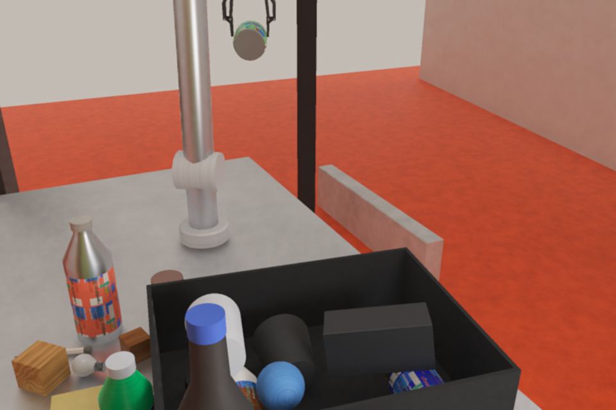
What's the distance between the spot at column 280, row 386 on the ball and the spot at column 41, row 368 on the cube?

It comes to 34 centimetres.

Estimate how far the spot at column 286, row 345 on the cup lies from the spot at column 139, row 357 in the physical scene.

Roughly 23.3 centimetres.

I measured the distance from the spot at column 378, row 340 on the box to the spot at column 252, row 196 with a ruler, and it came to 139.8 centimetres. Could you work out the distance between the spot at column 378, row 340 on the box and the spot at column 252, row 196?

It comes to 139.8 centimetres.

